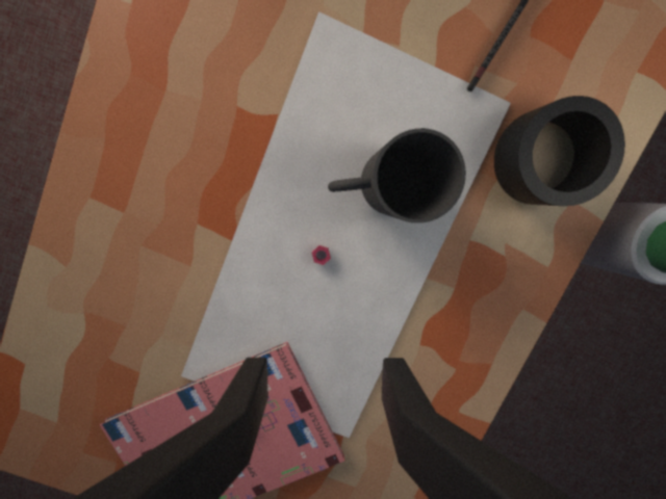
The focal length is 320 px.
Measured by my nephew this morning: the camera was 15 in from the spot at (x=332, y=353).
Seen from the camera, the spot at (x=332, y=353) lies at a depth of 15 in.
